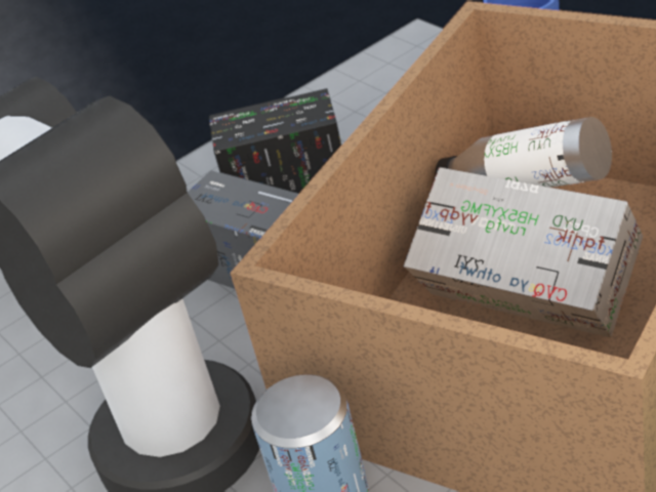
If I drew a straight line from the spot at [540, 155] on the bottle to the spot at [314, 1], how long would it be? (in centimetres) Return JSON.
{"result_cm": 240}

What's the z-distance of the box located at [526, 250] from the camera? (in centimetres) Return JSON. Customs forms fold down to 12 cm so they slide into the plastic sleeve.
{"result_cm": 94}

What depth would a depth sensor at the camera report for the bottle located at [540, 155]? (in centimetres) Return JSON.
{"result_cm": 96}

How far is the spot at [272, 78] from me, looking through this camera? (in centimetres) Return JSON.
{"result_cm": 299}

